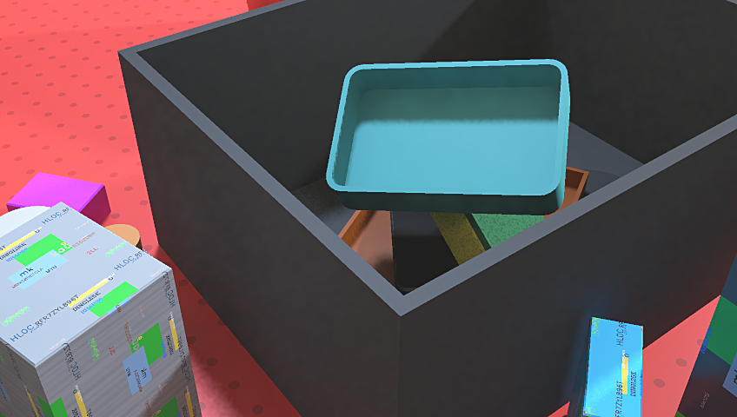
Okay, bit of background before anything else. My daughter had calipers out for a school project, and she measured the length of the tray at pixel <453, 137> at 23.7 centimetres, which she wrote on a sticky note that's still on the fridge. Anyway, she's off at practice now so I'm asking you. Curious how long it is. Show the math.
Actual size ≈ 23.7 cm (as stated)
So the length is 23.7 cm.
